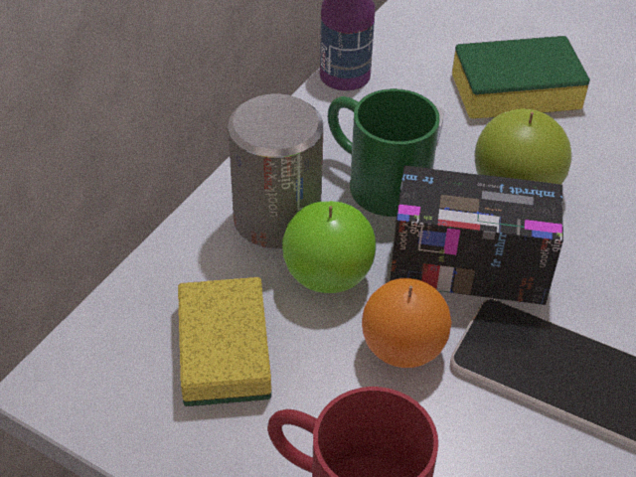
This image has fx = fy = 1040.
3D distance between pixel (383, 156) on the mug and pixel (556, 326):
19.1 cm.
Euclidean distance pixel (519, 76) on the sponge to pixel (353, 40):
15.8 cm.
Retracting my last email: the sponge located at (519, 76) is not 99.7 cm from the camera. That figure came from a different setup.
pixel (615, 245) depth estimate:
87 cm.
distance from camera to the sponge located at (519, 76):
96.9 cm.
